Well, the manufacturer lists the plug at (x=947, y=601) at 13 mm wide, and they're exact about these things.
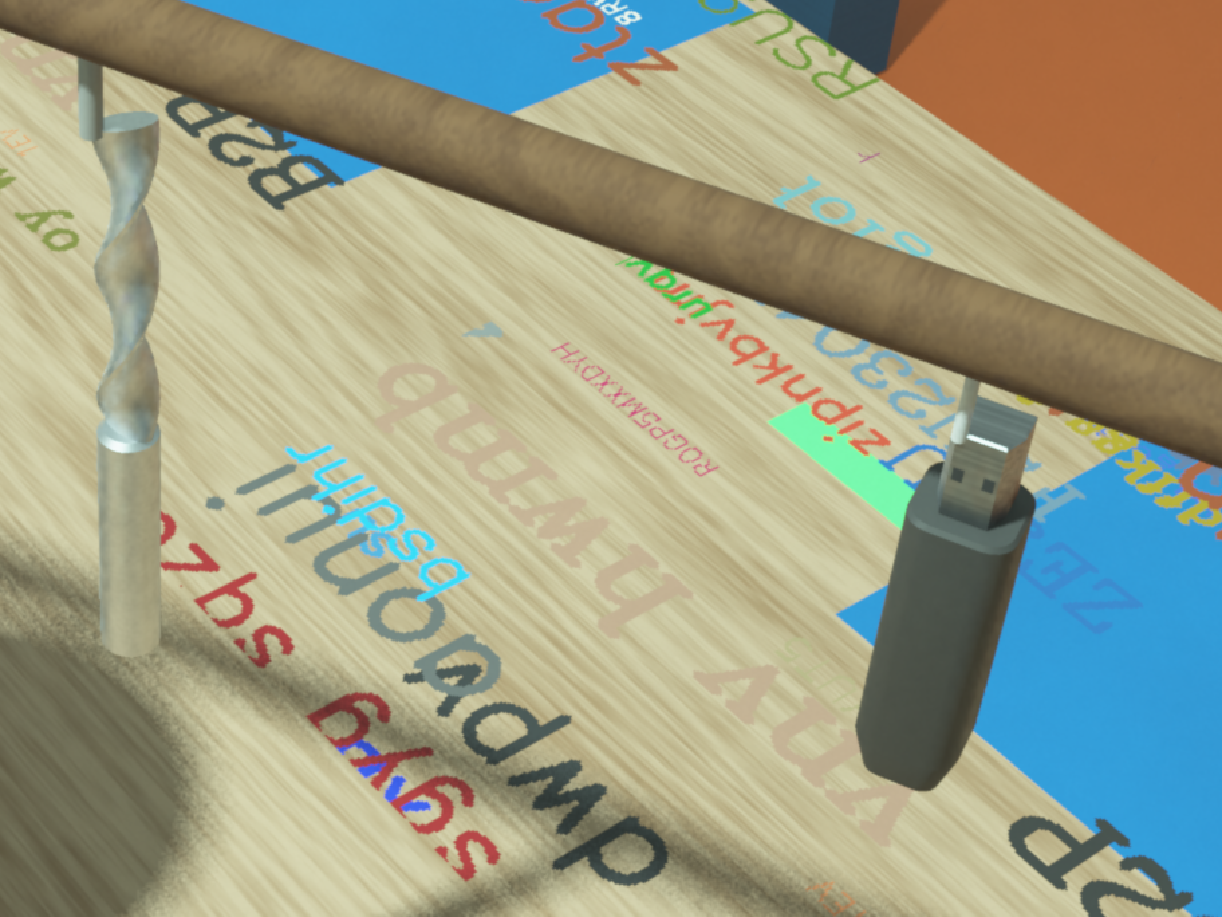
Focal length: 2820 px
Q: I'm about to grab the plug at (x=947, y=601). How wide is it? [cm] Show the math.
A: Actual size = 1.3 cm (your figure)
Answer: 1.3 cm
